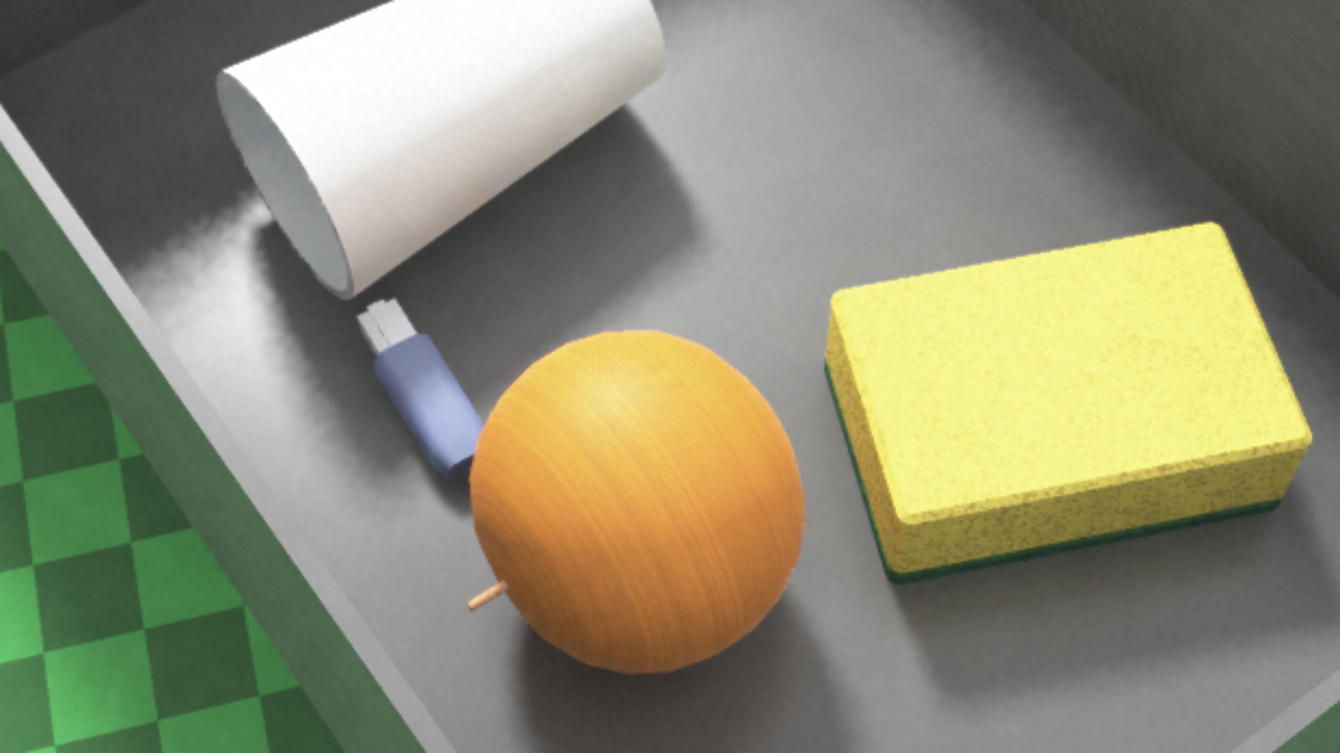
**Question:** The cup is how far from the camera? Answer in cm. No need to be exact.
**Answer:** 58

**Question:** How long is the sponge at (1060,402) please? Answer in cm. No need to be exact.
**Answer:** 11

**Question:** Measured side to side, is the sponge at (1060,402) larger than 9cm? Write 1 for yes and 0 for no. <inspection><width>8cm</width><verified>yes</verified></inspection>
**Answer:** 0.

